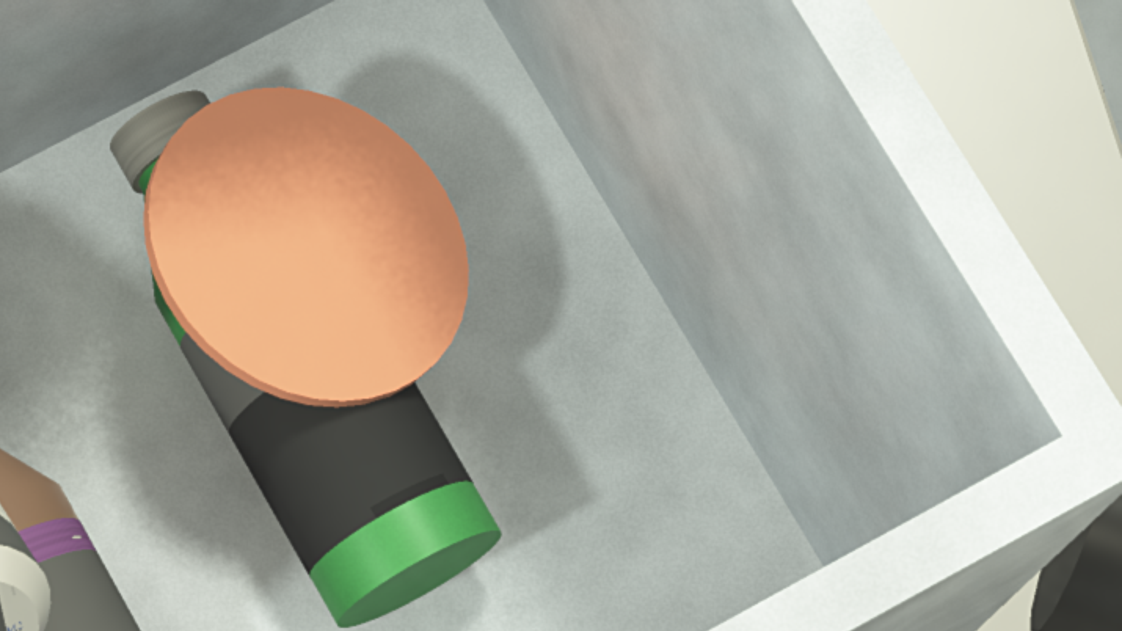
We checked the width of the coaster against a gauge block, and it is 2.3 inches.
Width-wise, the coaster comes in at 2.3 inches.
